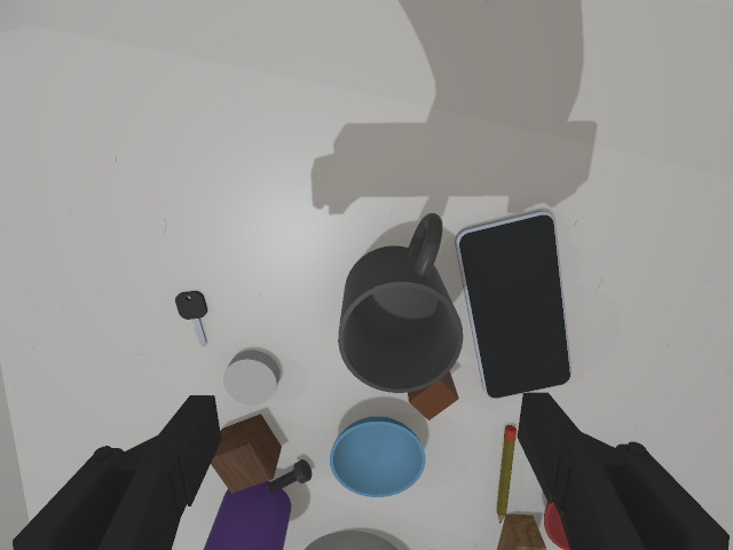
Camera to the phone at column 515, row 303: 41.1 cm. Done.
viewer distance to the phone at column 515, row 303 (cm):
41.1
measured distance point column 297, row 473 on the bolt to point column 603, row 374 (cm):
34.9
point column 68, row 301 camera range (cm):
42.3
